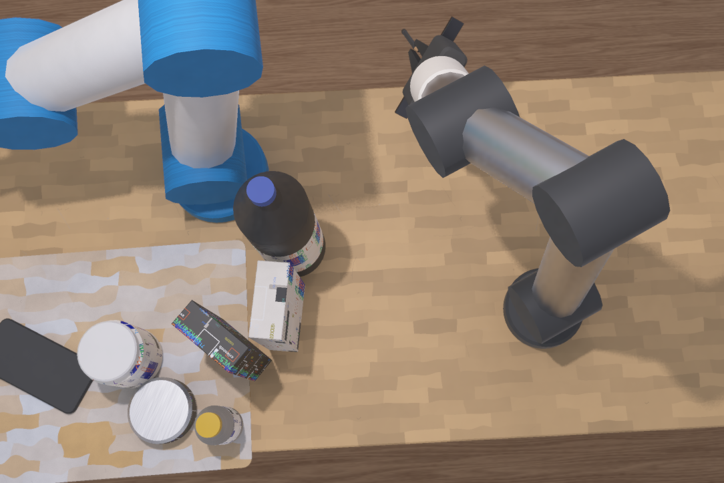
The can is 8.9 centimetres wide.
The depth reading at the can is 117.5 centimetres.
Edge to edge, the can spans 8.9 centimetres.
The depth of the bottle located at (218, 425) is 109.7 centimetres.
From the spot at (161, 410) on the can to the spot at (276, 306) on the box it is 24.4 centimetres.
